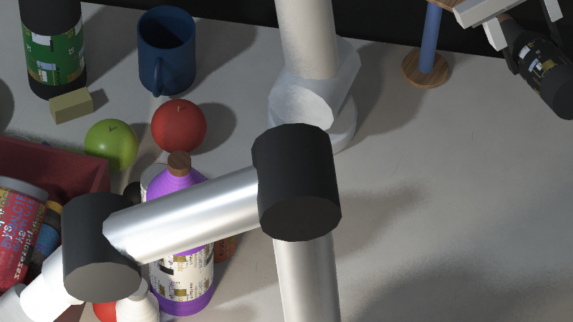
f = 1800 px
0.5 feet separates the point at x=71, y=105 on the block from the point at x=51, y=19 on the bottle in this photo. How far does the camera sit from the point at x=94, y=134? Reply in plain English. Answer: The camera is 8 feet from the point at x=94, y=134.
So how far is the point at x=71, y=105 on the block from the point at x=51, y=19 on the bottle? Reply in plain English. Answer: That's given as 0.5 feet.
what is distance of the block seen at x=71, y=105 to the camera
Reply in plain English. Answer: It's 8.2 feet away.
